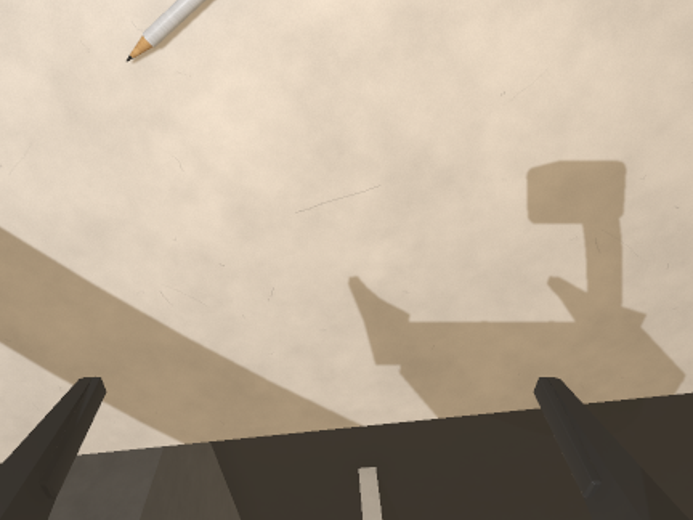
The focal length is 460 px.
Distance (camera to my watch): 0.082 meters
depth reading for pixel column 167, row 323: 0.32 meters
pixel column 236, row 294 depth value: 0.31 meters
